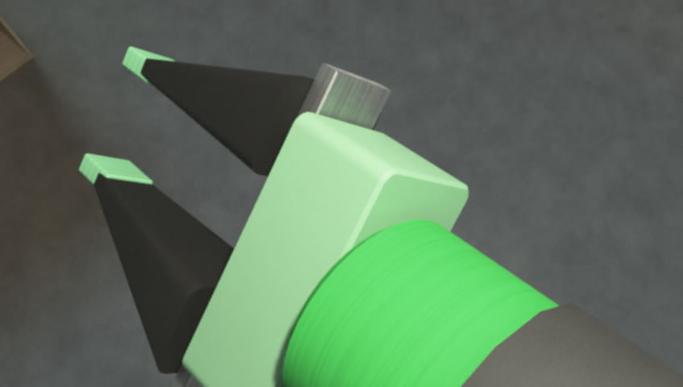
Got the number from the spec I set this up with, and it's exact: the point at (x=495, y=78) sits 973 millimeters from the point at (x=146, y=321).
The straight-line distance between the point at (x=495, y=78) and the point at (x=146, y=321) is 973 millimeters.
